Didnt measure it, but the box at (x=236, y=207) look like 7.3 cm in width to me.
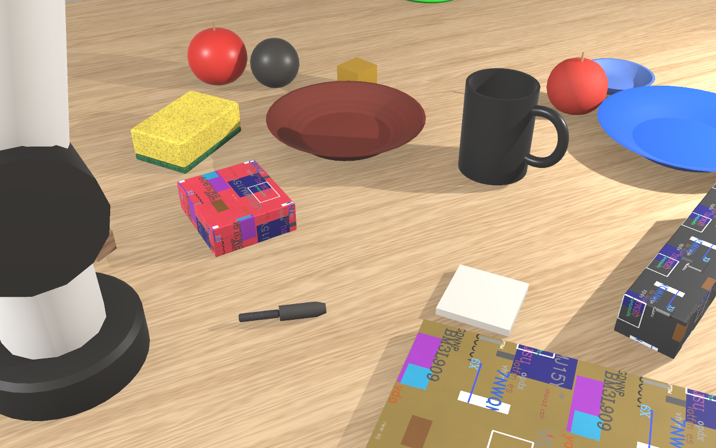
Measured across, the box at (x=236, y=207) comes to 8.3 cm.
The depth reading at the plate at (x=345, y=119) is 79.4 cm.
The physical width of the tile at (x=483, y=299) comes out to 5.7 cm.
